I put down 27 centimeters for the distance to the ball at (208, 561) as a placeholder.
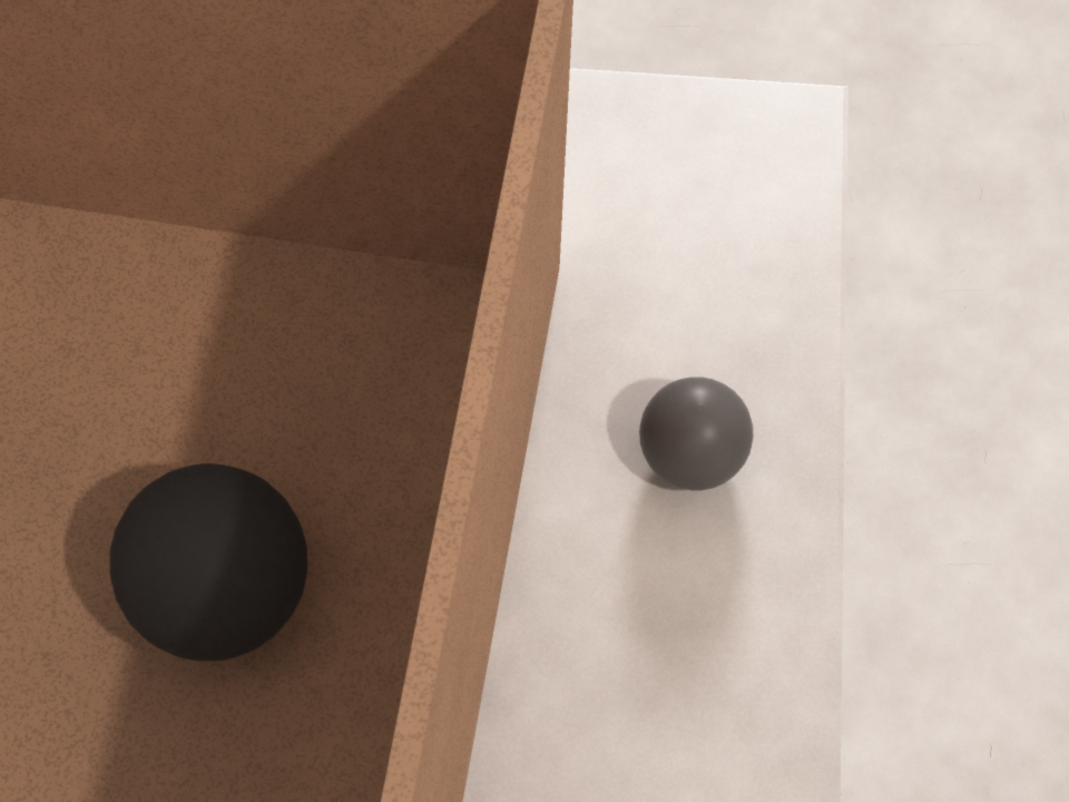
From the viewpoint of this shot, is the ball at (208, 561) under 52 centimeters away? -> Nope
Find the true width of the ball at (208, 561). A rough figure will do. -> 6 centimeters
